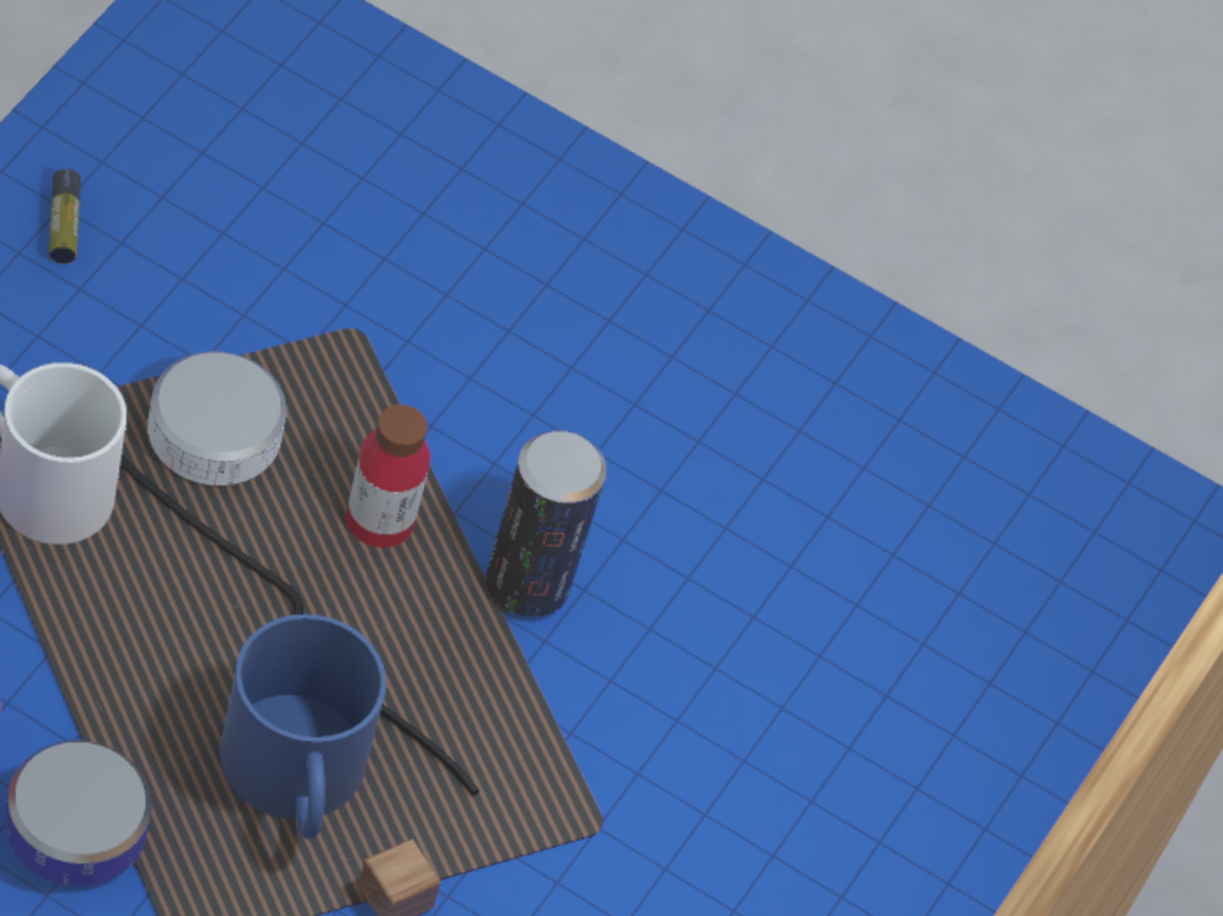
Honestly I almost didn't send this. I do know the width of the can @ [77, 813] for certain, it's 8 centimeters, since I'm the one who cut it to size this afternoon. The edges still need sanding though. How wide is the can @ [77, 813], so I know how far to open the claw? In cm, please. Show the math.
Real size = 8.0 cm (as stated)
No estimate is needed, so the answer is 8.0 cm.
